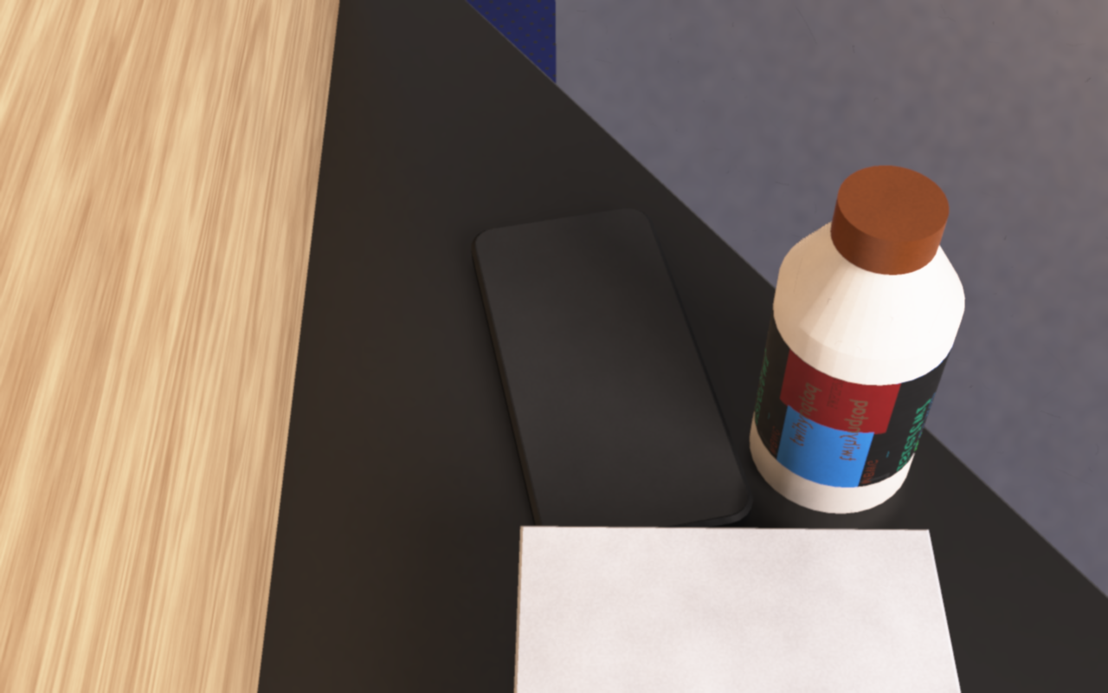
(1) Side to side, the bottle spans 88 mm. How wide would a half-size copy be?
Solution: That comes to 44 mm.
